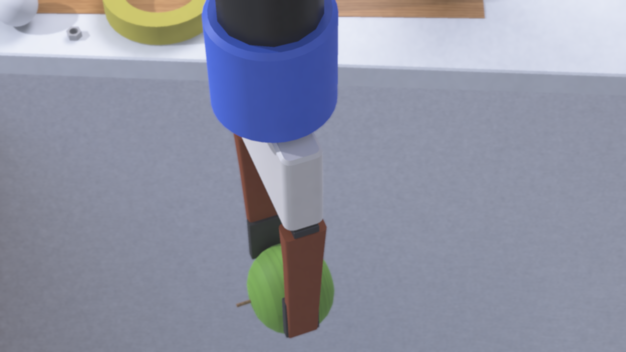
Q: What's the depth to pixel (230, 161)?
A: approximately 232.3 centimeters
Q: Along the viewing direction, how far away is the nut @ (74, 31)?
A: approximately 119.4 centimeters
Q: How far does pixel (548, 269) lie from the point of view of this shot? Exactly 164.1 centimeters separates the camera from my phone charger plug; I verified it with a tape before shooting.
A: approximately 215.7 centimeters
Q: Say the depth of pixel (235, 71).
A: approximately 64.6 centimeters
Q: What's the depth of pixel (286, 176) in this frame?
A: approximately 68.6 centimeters
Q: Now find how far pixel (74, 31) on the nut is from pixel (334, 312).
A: approximately 101.9 centimeters
